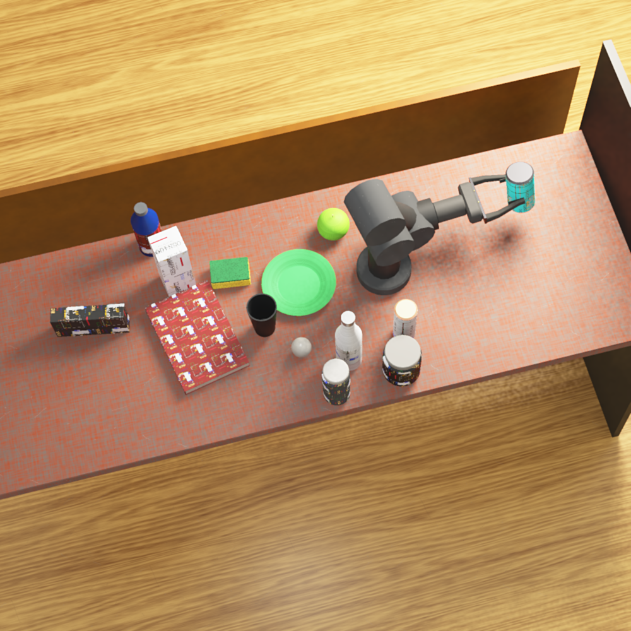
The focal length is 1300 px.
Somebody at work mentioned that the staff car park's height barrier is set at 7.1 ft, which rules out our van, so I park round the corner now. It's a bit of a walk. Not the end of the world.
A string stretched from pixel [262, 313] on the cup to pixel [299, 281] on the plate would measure 0.4 ft.
